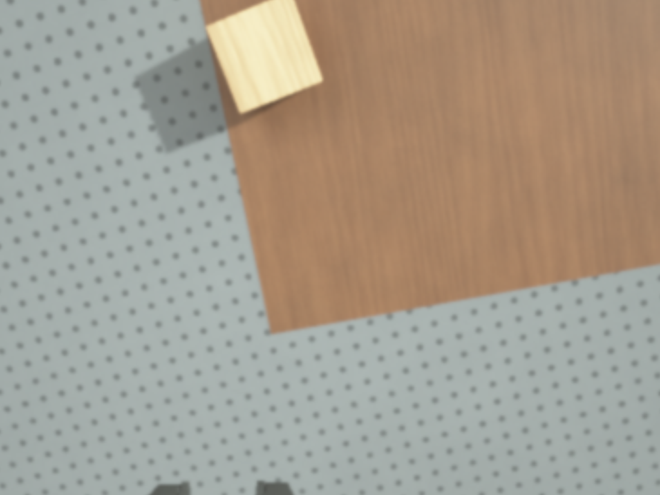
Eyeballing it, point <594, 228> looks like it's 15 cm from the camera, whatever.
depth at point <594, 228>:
29.3 cm.
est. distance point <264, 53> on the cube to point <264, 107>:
3.5 cm.
